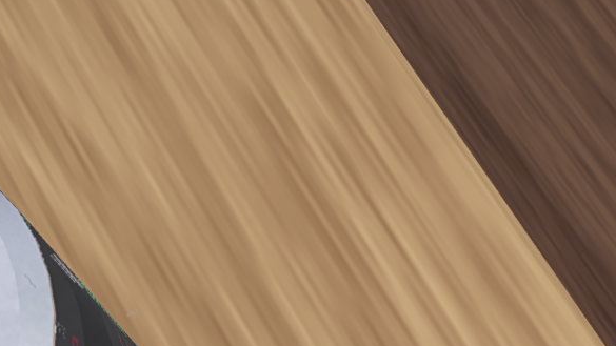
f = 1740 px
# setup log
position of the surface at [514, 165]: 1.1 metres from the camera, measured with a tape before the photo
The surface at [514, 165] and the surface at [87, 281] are 0.726 metres apart.
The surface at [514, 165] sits 1.1 metres from the camera.
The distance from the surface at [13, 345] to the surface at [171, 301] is 0.124 metres.
